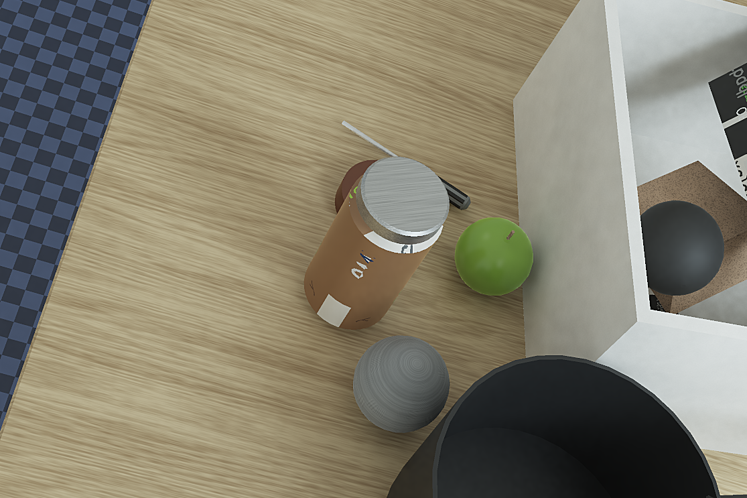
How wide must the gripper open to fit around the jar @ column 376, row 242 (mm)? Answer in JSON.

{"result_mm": 64}

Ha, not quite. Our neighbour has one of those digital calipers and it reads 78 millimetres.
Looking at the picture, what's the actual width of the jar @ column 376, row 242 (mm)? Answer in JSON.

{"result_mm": 78}

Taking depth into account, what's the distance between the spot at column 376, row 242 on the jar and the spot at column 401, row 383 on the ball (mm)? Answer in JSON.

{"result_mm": 119}

